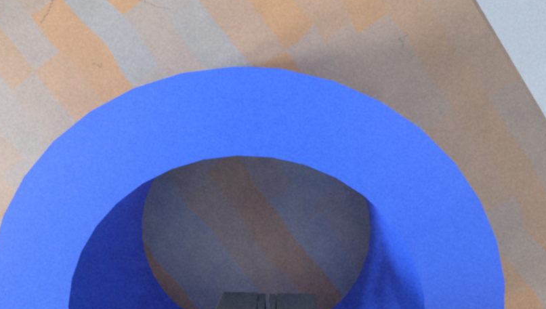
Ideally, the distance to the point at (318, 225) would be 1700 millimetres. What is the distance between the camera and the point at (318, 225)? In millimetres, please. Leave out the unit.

130

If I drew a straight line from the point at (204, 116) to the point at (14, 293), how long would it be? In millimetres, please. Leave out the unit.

55

